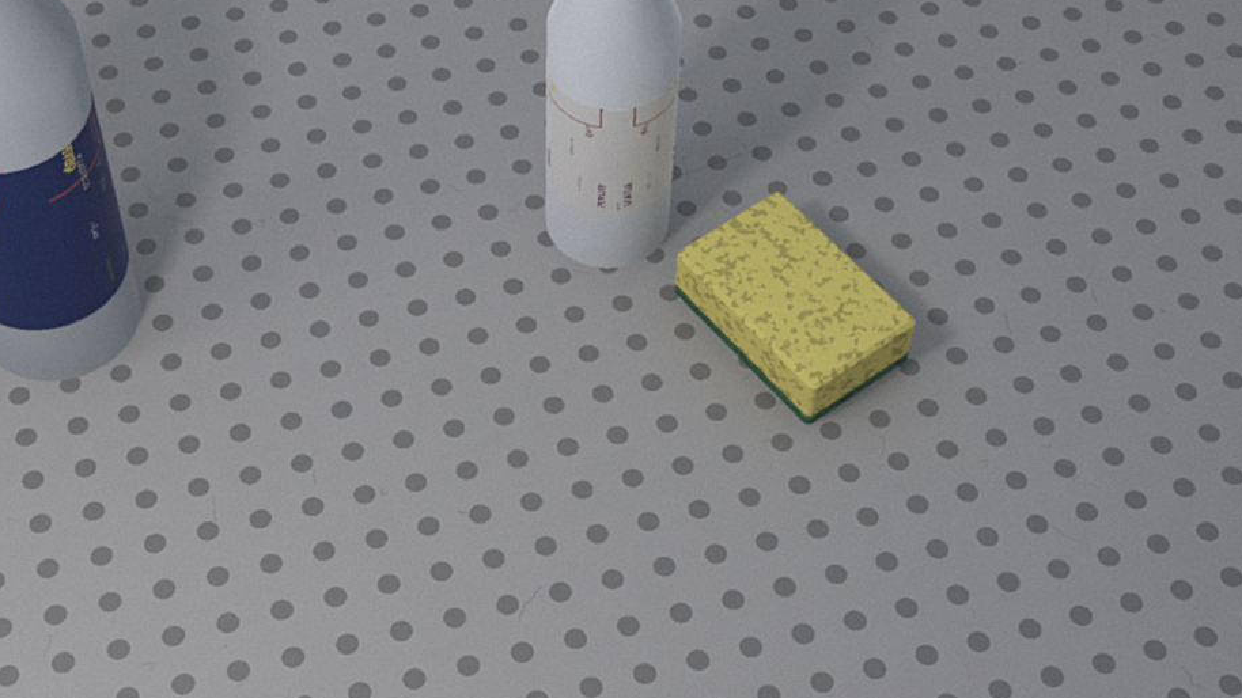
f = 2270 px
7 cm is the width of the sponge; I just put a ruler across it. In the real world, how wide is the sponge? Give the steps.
True size ~ 7.0 cm (your figure)
There's nothing to calculate: the width is 7.0 cm.
